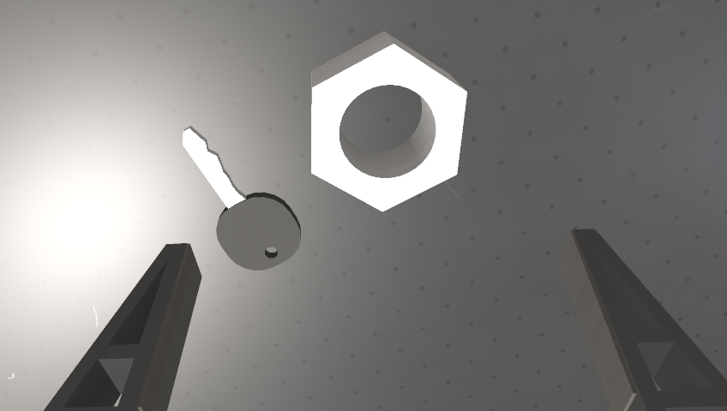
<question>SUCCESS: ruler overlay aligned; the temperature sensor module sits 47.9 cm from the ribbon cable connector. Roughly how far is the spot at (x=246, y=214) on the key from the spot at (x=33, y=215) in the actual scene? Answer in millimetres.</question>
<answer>They're about 62mm apart.</answer>
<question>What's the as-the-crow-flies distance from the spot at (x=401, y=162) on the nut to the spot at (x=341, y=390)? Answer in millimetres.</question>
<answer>roughly 95mm</answer>
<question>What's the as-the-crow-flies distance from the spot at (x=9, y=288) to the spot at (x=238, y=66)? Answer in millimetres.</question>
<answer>roughly 102mm</answer>
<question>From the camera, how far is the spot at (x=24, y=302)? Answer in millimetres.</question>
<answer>180mm.</answer>
